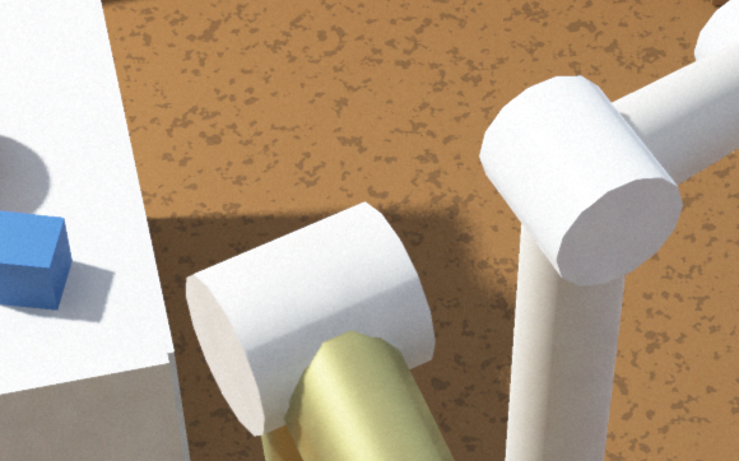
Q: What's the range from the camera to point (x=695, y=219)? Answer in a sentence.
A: Its depth is about 177.7 centimetres.
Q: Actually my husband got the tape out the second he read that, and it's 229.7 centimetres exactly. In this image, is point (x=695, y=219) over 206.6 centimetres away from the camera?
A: yes
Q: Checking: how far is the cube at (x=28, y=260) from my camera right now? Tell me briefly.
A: 163.7 centimetres.
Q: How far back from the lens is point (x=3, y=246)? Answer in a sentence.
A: It's 164.5 centimetres away.
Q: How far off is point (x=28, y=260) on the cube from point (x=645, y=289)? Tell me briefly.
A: Straight line: 75.7 centimetres.
